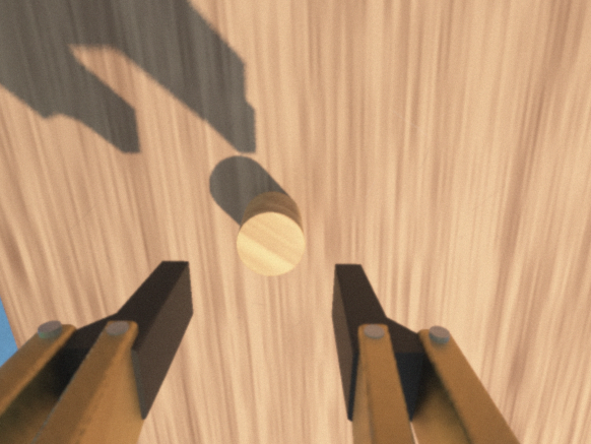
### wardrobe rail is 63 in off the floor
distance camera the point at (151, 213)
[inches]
8.1 in

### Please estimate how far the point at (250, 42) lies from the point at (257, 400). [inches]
8.4 in

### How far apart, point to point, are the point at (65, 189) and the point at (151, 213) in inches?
1.7 in

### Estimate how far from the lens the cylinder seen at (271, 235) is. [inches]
6.8 in

